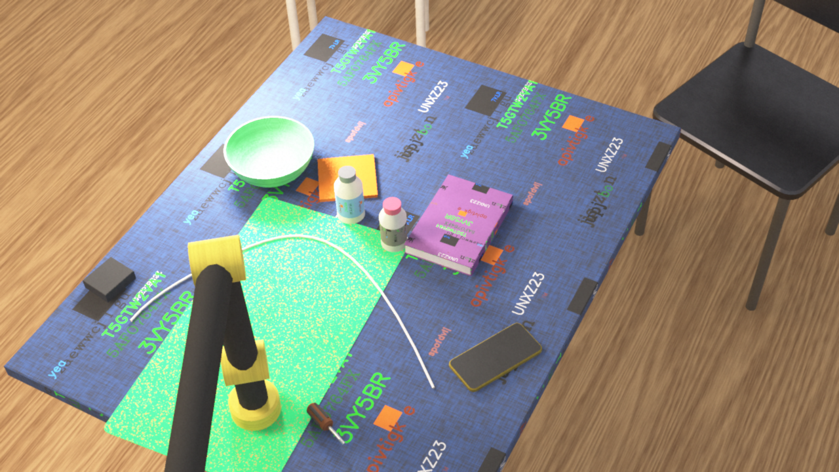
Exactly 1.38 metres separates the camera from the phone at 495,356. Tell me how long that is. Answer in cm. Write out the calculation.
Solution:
Distance: about 138.0 cm, as given
Opposite edges: (458, 378), (531, 335)
Size in pixels = sqrt((531 - 458)^2 + (378 - 335)^2) = 85 px
Focal length: about 1130 px
Actual size = distance * size in pixels / focal length = 138.0 * 85 / 1130 = 10.4 cm
